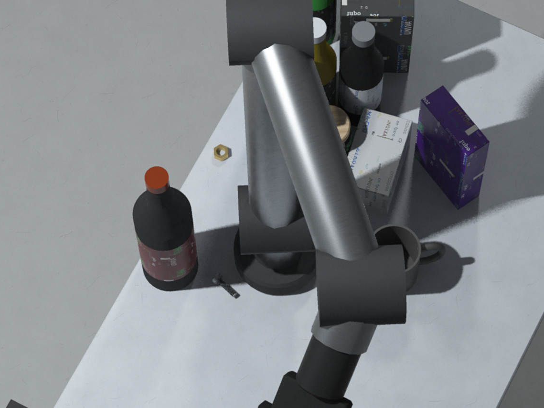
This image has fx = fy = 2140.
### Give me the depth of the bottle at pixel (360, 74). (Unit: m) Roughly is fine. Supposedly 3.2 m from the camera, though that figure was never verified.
2.8 m

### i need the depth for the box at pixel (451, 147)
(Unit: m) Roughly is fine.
2.8 m

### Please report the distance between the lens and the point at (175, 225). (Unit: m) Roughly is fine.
2.7 m

